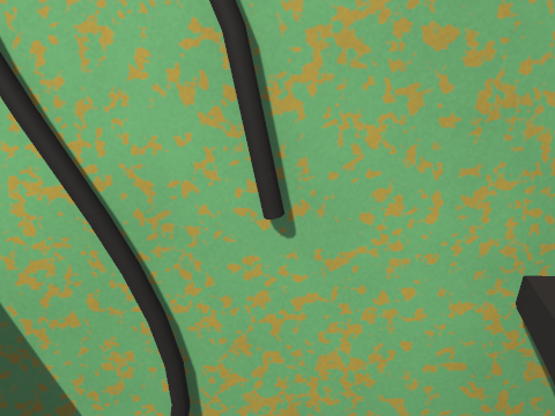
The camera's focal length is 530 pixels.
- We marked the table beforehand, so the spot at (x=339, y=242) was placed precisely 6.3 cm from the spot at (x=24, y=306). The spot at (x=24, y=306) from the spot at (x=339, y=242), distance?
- 6.3 cm
